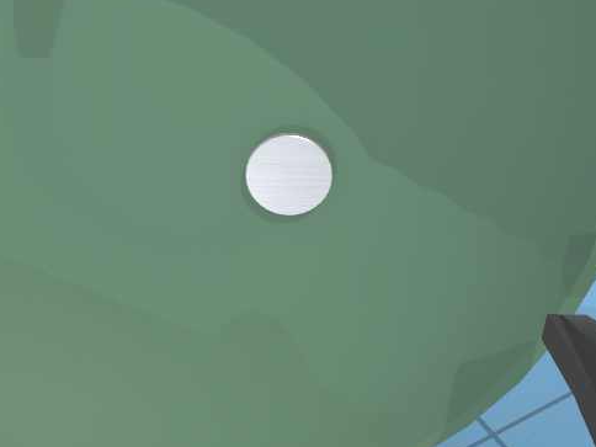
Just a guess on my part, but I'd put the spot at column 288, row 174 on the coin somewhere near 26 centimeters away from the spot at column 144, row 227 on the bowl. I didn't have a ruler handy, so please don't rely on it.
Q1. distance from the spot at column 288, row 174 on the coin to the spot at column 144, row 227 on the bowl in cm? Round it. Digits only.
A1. 4

